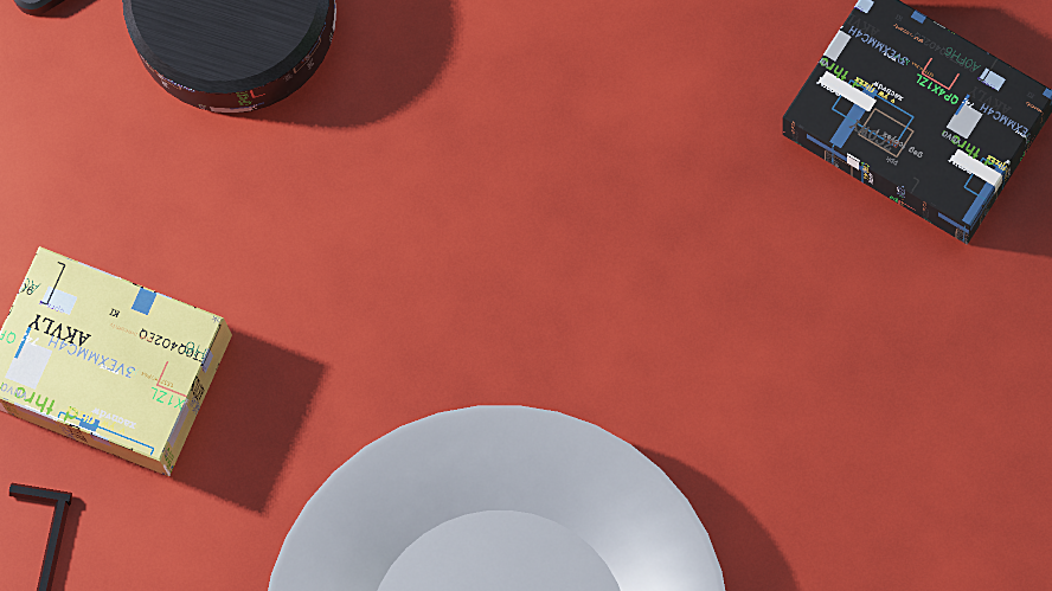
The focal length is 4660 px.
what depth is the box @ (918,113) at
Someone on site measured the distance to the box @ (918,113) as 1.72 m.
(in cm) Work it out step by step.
Depth = 172.0 cm (your figure)
Answer: 172.0 cm
